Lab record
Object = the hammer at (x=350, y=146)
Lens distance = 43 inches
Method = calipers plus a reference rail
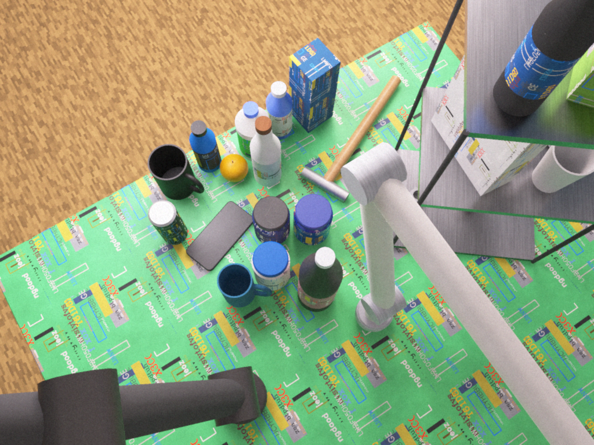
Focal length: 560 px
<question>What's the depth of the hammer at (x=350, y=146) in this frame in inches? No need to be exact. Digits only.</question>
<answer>43</answer>
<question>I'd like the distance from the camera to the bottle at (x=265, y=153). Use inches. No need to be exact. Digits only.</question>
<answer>38</answer>
